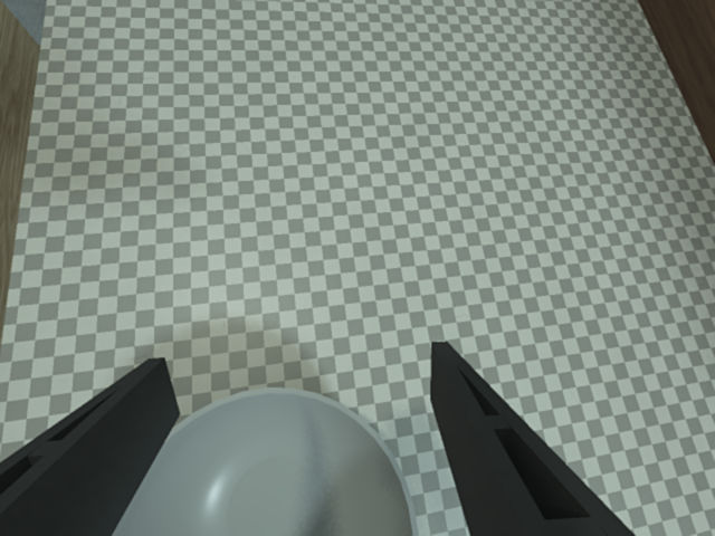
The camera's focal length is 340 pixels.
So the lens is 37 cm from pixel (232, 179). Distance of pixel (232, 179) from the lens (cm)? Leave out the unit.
37
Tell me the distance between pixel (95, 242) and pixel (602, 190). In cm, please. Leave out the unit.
58
